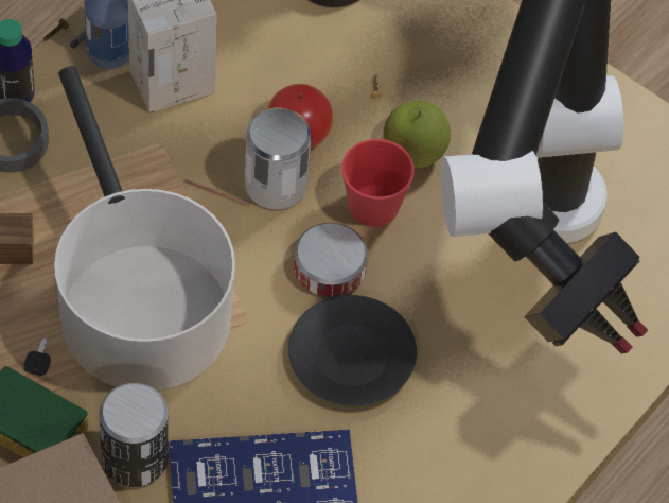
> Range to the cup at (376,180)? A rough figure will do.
332 cm.
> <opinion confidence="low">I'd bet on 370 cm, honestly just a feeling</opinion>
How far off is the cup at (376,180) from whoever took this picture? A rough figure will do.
332 cm.
